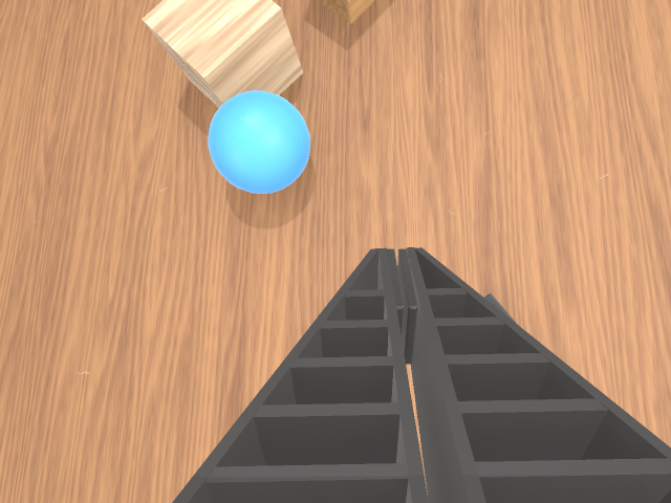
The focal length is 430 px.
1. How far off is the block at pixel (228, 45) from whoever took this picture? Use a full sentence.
Measured from the camera, the block at pixel (228, 45) is 18.9 cm away.
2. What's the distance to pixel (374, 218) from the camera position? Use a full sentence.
Measured from the camera, pixel (374, 218) is 21.1 cm away.
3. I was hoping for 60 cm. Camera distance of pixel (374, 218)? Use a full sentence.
The range from the camera to pixel (374, 218) is 21.1 cm.
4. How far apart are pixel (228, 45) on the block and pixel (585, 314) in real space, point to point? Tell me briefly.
Straight-line distance, pixel (228, 45) on the block to pixel (585, 314): 19.6 cm.
